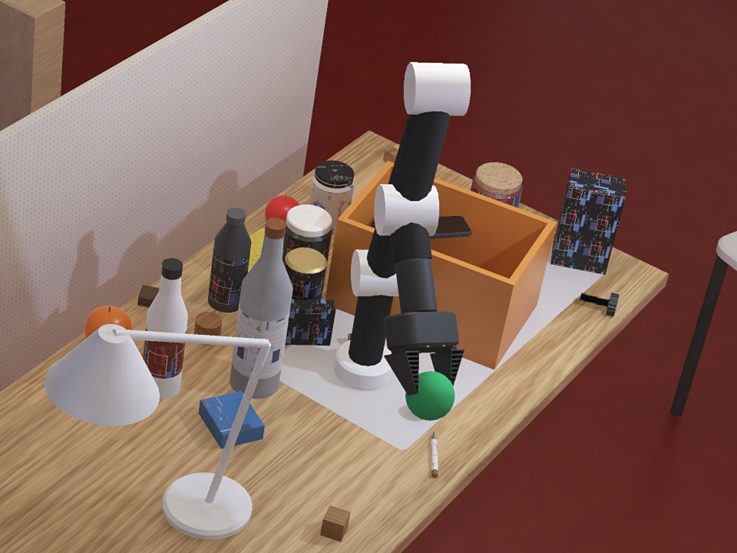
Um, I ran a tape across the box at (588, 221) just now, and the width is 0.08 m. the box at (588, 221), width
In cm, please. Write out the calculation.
Physical size = 8.0 cm (given)
No estimate is needed, so the answer is 8.0 cm.
